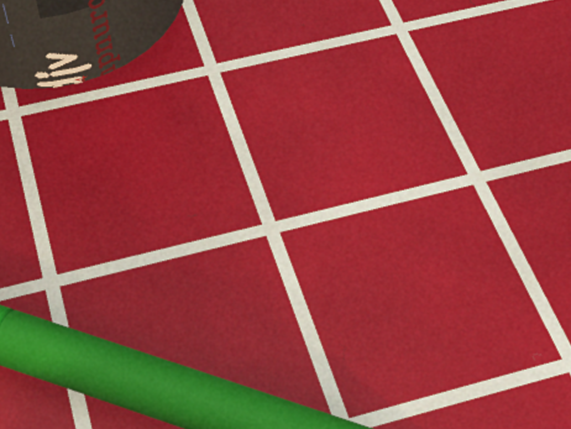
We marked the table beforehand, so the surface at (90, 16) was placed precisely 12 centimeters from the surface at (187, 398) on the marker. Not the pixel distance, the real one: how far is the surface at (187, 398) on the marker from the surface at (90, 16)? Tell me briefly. I get 12 centimeters.
